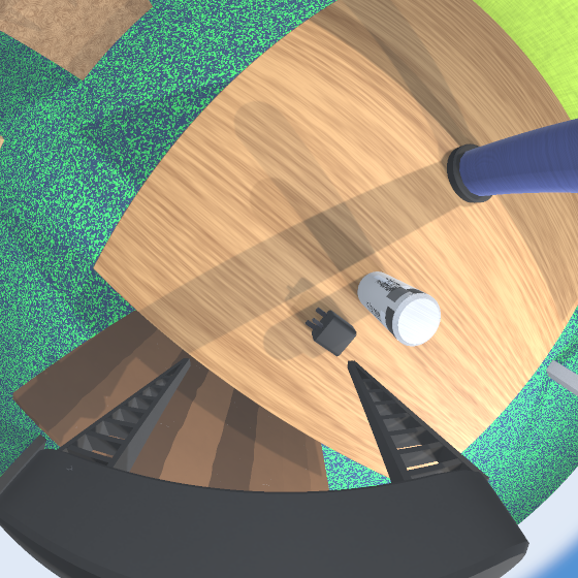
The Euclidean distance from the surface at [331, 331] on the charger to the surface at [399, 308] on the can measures 122 millimeters.
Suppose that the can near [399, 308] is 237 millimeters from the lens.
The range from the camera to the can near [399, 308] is 237 millimeters.
